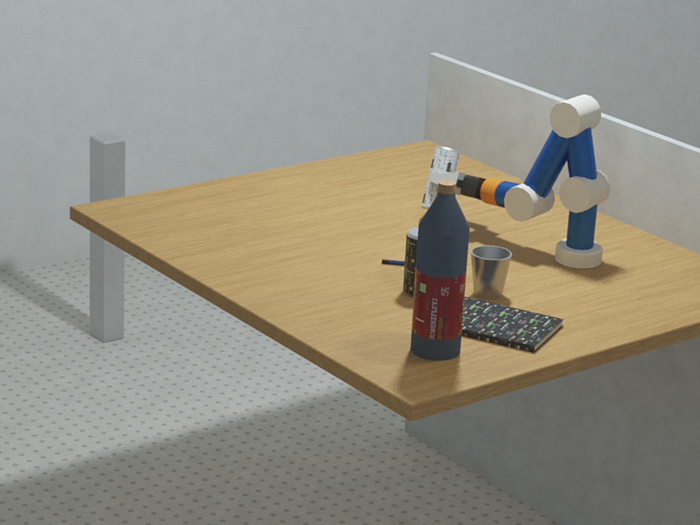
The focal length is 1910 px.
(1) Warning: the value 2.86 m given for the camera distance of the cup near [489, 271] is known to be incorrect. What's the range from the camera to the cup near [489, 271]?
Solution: 3.55 m
